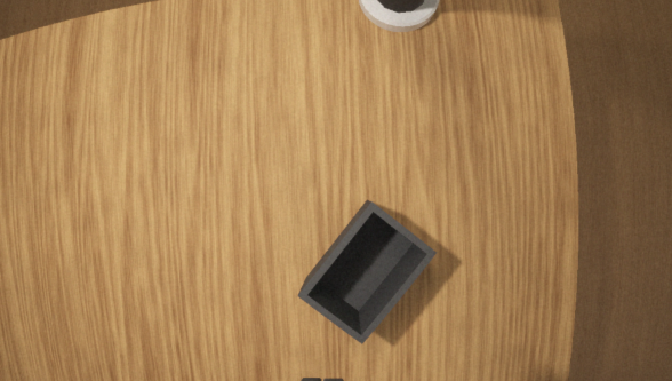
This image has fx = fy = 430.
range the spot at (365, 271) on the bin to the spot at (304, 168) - 126 millimeters
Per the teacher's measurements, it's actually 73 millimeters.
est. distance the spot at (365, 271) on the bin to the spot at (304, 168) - 73 millimeters
